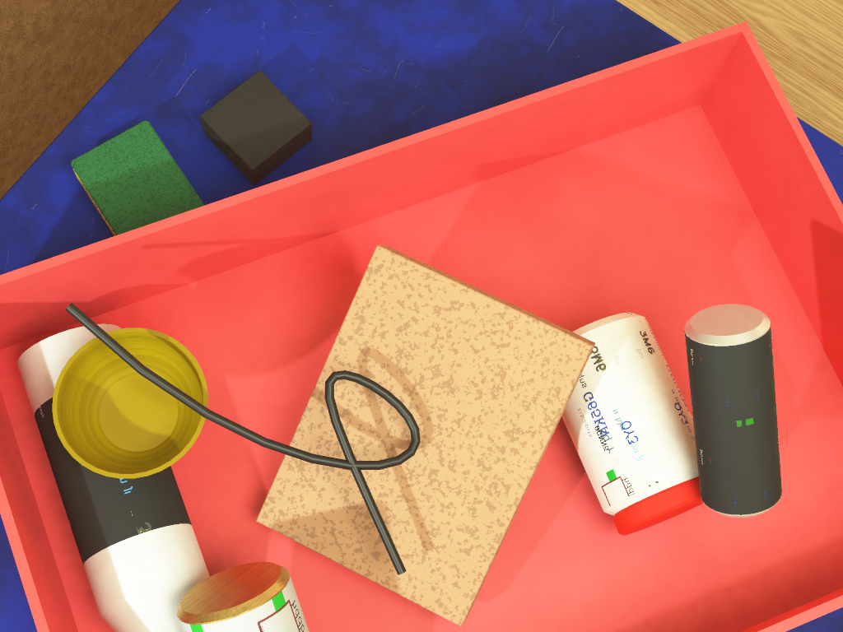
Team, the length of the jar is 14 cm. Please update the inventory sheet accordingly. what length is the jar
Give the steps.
Physical size = 14.0 cm, as given
There's nothing to calculate: the length is 14.0 cm.
